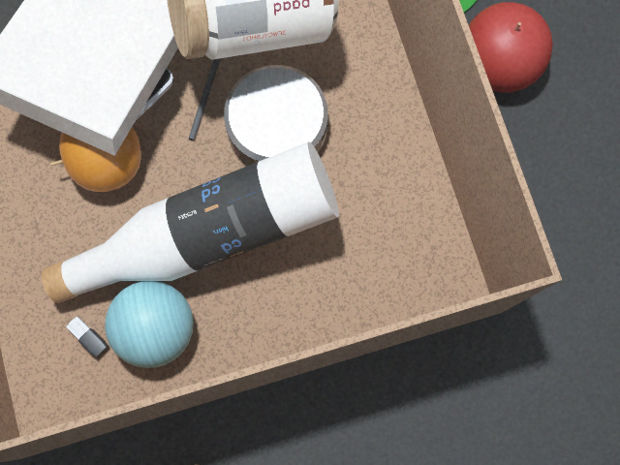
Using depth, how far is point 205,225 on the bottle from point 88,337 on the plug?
146 millimeters
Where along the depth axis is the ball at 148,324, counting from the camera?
618 millimeters
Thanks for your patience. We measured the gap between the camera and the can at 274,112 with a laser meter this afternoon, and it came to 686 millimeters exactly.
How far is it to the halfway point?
343 millimeters
